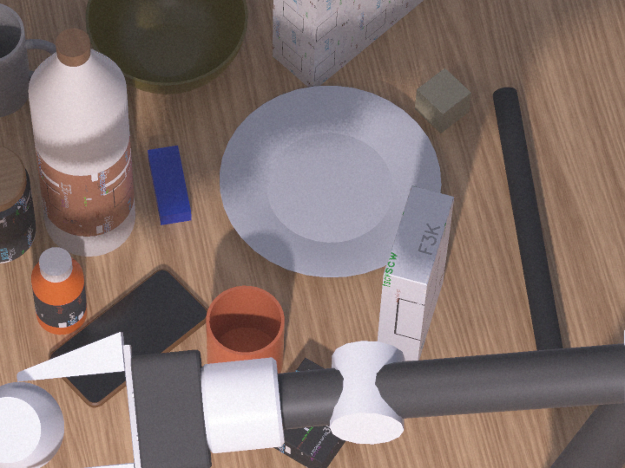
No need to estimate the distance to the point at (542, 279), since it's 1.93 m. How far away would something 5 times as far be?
9.65 m
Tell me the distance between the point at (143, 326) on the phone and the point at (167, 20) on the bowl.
About 0.25 m
